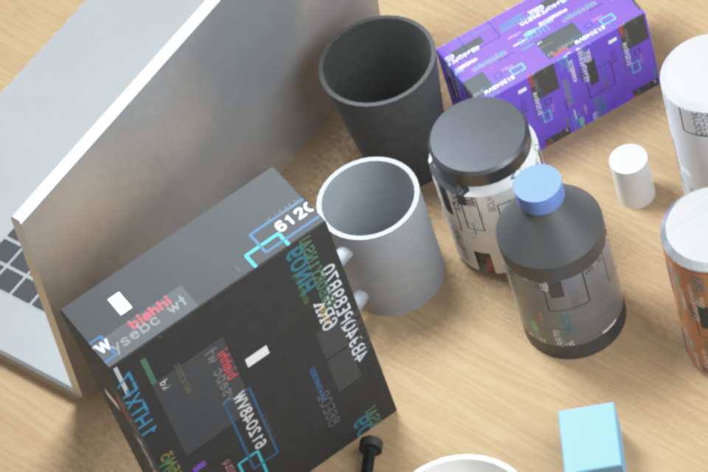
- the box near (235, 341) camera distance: 1.72 m
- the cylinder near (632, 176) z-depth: 1.88 m
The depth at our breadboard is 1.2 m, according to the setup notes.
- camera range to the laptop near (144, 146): 1.81 m
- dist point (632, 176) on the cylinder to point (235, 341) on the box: 0.32 m
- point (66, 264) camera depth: 1.8 m
